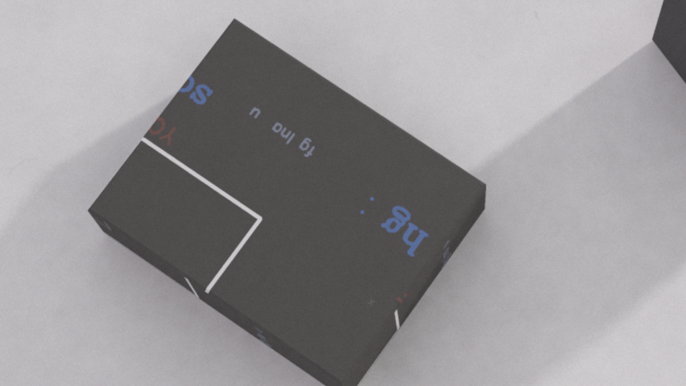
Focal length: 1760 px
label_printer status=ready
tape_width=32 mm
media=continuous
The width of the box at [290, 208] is 90 mm.
